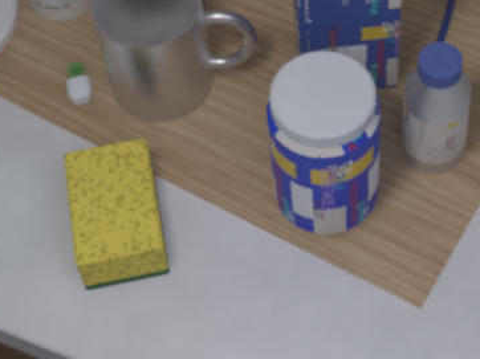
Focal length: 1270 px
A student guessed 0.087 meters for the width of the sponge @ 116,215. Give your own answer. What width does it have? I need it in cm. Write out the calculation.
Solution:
Distance ≈ 86.1 cm
Edge pixels: (70, 221), (158, 207)
Apparent span = √((158 - 70)² + (221 - 207)²) = 89 px
Actual span = distance · apparent span / focal length = 86.1 · 89 / 1270 = 6.0 cm
